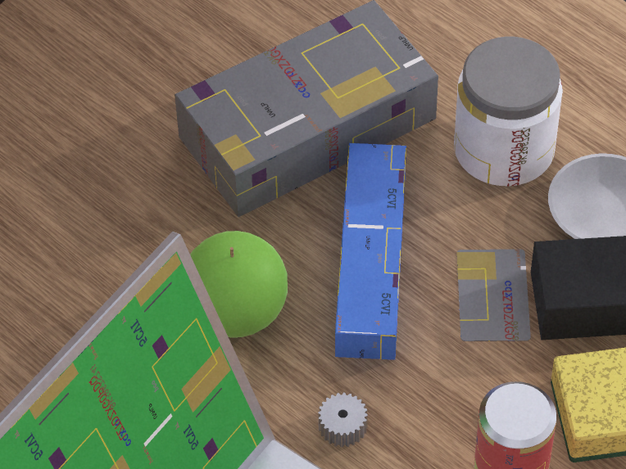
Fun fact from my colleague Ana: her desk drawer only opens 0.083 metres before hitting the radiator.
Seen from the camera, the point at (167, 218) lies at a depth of 1.7 metres.
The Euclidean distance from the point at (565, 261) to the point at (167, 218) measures 0.3 metres.
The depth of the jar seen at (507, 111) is 1.7 metres.
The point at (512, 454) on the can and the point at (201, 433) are 0.2 metres apart.
